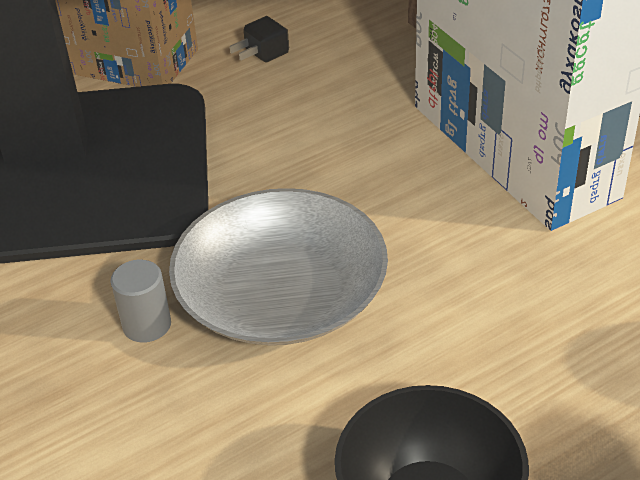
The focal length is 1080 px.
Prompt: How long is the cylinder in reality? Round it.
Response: close to 0.05 meters

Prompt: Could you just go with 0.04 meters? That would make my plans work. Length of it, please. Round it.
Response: I'd say 0.05 meters.

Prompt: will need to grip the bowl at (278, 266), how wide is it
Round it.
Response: Approximately 0.13 meters.

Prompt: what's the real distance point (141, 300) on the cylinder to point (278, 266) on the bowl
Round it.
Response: Looks like 0.1 meters.

